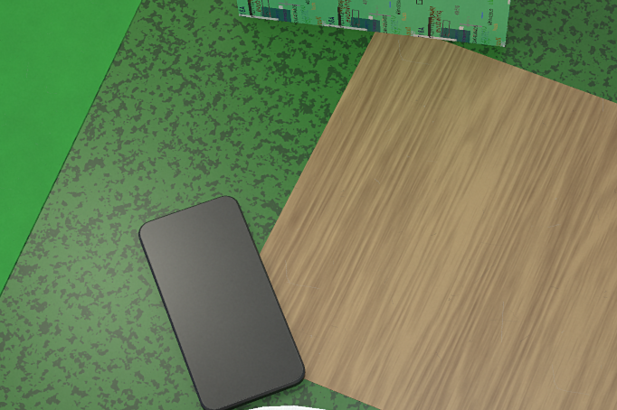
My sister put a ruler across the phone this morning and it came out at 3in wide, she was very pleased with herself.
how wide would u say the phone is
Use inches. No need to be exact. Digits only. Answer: 3
